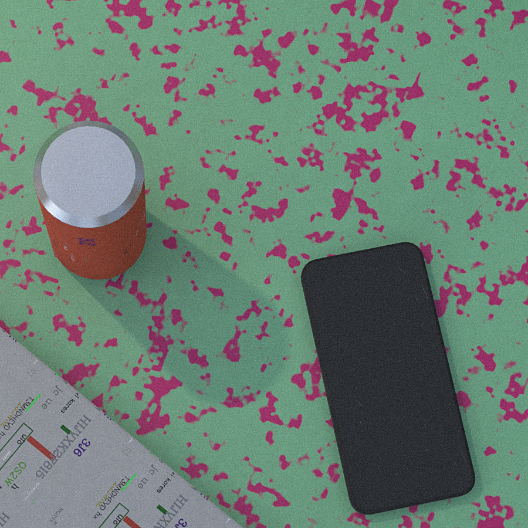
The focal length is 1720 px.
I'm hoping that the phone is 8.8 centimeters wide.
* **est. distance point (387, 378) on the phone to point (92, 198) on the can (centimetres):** 21.1
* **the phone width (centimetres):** 6.8
